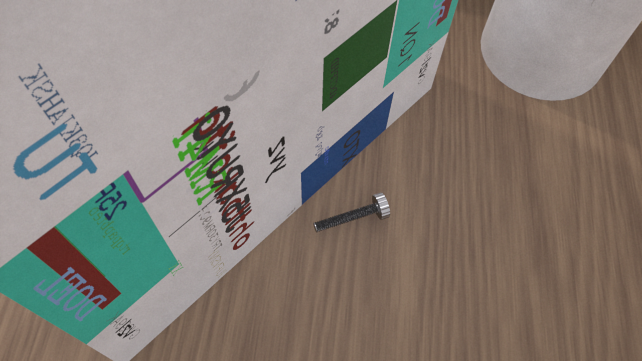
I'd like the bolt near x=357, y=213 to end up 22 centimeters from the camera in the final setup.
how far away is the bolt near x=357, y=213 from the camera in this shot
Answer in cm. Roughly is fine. 26 centimeters
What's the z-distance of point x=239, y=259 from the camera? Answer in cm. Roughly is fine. 25 centimeters
